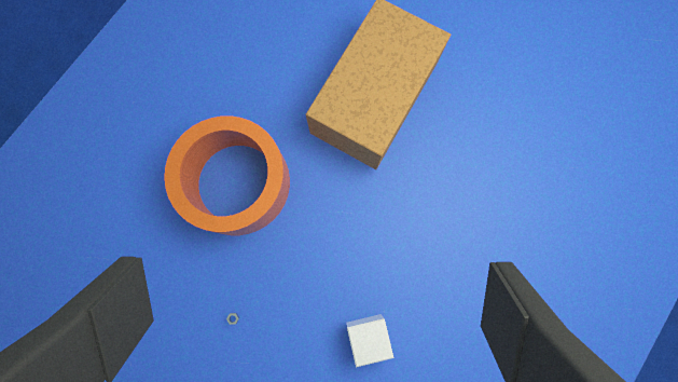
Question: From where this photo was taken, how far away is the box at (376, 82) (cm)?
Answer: 35.8

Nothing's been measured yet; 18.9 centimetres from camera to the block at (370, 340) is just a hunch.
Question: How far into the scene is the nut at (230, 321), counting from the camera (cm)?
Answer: 37.3

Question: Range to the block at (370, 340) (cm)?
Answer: 34.2

